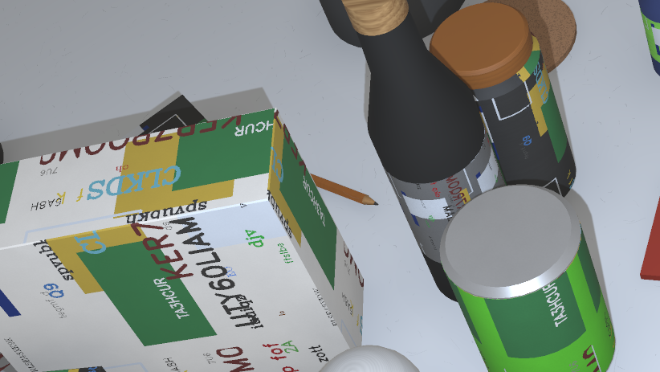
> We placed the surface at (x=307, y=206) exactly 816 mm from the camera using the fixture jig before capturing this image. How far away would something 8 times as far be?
6528 mm
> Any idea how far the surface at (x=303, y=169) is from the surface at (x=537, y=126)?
139 mm
